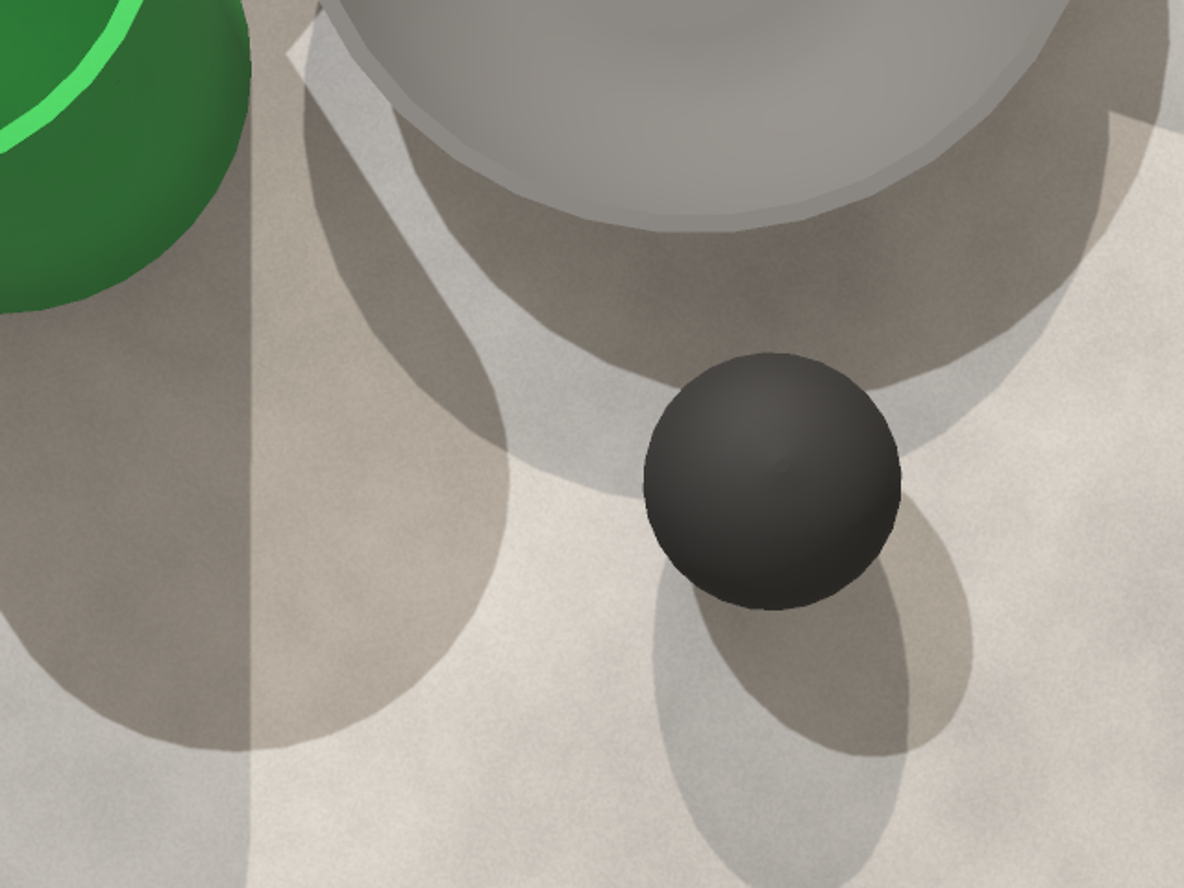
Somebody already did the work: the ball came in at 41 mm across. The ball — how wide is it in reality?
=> 41 mm.
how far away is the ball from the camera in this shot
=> Approximately 395 mm.
